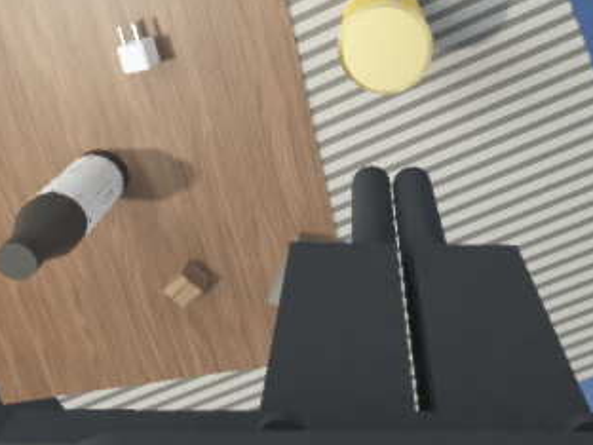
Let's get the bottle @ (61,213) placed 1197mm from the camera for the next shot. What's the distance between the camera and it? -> 517mm
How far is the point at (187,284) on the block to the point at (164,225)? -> 60mm
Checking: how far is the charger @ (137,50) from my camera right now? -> 531mm
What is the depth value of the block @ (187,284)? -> 639mm
